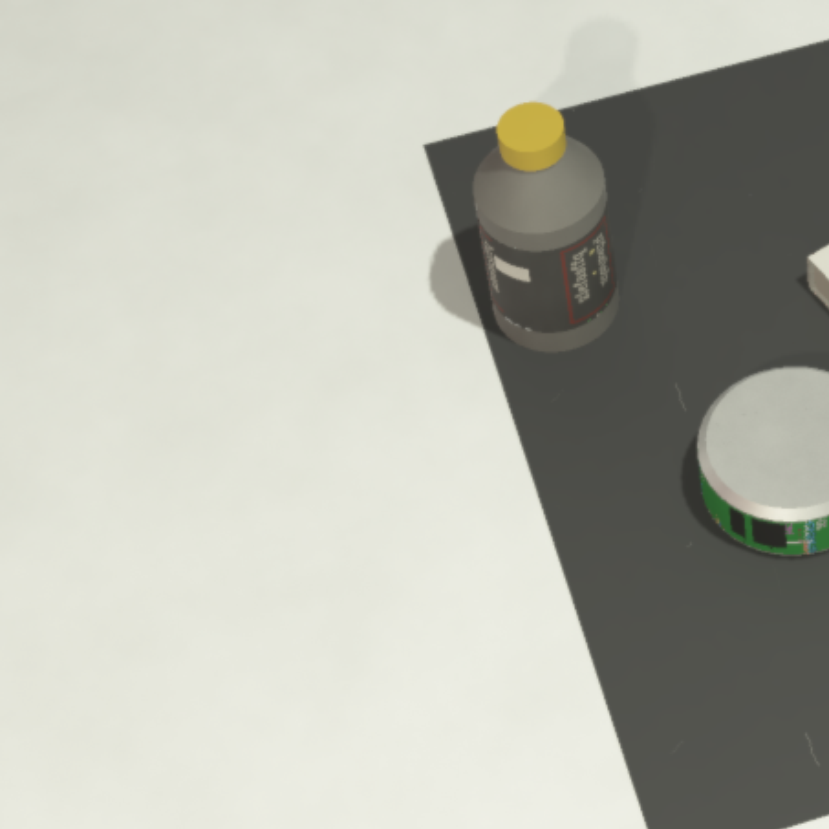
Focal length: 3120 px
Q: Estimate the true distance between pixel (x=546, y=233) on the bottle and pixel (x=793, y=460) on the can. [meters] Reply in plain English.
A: Just about 0.15 m.
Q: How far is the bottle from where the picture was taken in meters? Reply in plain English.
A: Maybe 1.41 m.
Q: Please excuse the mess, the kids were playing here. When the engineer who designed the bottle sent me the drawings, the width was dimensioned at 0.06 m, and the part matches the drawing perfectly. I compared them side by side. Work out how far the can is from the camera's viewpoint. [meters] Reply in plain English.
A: 1.43 m.
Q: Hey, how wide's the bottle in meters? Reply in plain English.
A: That's given as 0.06 m.
